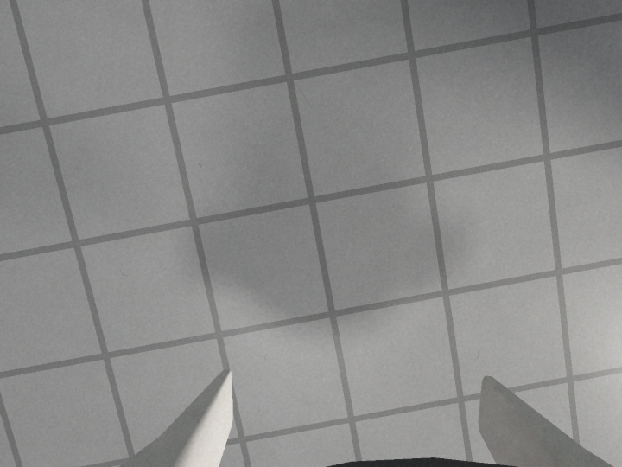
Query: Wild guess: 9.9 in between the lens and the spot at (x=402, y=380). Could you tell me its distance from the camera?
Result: approximately 7.5 in
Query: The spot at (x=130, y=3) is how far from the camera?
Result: approximately 6.6 in
